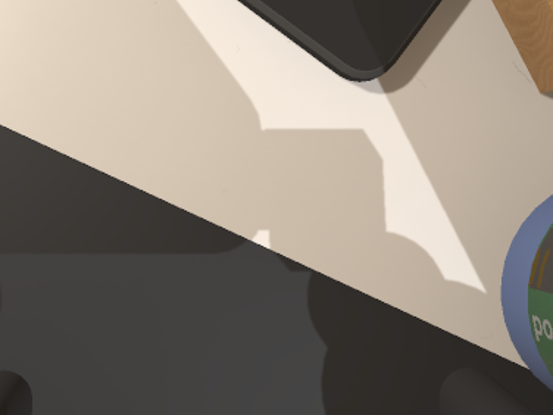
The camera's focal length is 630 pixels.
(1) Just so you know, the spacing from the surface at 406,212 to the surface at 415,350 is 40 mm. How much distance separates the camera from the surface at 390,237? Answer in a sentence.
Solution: That's 189 mm.
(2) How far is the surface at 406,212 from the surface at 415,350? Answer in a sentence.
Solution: I get 40 mm.
